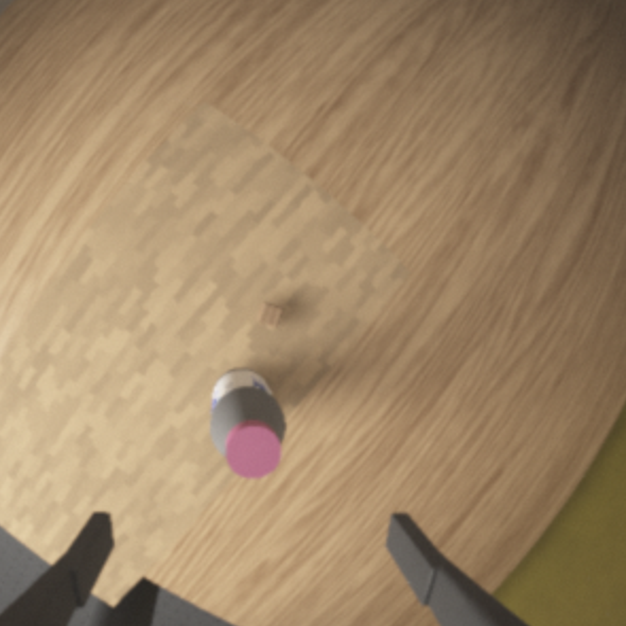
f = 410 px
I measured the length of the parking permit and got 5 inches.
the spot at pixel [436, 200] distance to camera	15.8 inches
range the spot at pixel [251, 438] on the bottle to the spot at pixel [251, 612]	12.2 inches
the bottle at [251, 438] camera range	8 inches
